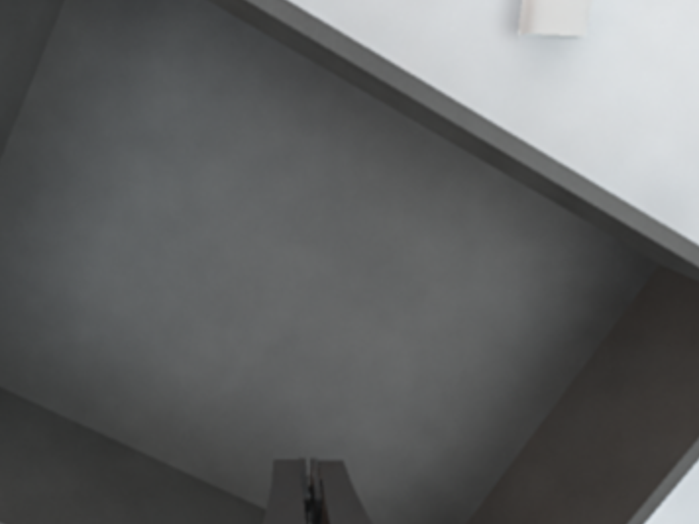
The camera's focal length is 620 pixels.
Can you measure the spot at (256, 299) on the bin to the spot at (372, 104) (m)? 0.088m.
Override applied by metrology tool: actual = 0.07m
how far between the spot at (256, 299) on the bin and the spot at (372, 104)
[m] 0.07m.
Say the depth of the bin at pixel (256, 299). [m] 0.198m.
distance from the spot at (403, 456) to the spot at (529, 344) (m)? 0.058m.
